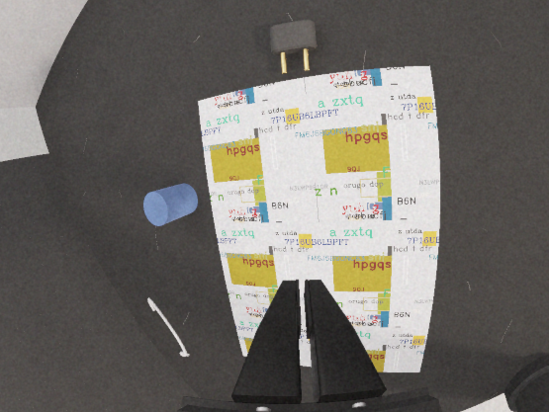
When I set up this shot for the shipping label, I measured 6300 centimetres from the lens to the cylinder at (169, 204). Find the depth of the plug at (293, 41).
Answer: approx. 19.4 centimetres
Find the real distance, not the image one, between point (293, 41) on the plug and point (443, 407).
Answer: approx. 42.5 centimetres
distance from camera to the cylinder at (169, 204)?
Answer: 6300 centimetres can't be right. It looks like about 23.8 centimetres.
